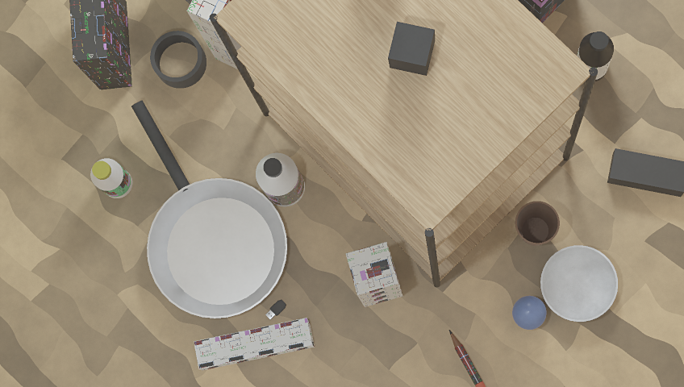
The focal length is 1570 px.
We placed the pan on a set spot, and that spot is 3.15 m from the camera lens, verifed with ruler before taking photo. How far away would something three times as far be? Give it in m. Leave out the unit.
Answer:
9.45
